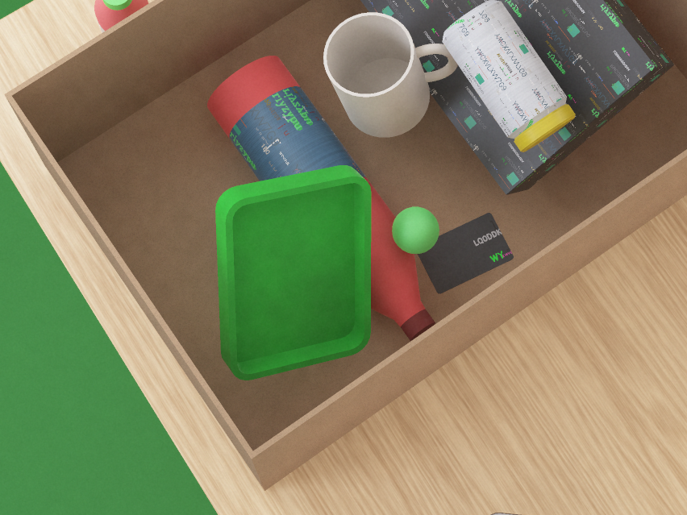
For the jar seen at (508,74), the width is 0.07 m.
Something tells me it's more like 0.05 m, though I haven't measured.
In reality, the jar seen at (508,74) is 0.07 m wide.
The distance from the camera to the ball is 1.7 m.
